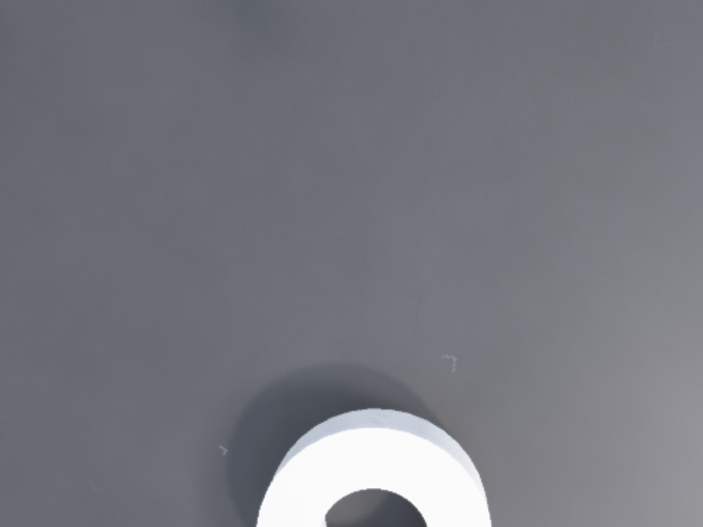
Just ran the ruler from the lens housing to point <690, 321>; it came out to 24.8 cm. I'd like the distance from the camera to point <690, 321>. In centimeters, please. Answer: The camera is 24.8 cm from point <690, 321>.
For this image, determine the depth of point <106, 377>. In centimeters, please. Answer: 26.4 cm from the camera.
